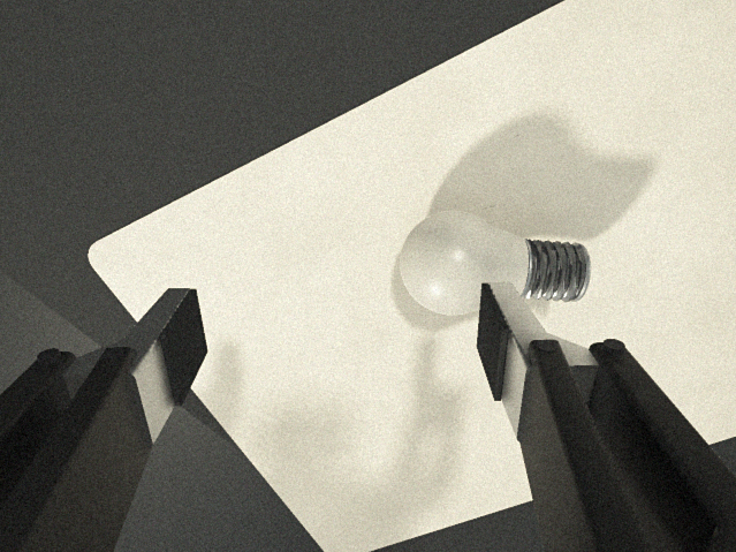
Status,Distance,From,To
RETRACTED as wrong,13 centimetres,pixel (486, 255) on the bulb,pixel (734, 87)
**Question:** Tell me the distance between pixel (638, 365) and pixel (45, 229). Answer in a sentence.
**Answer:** The vector from pixel (638, 365) to pixel (45, 229) has a length of 24 centimetres.

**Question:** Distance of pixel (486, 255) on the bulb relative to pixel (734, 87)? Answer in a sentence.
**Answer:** Pixel (486, 255) on the bulb and pixel (734, 87) are 12 centimetres apart.

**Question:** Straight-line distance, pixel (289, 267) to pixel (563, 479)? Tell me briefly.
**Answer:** Straight-line distance, pixel (289, 267) to pixel (563, 479): 18 centimetres.

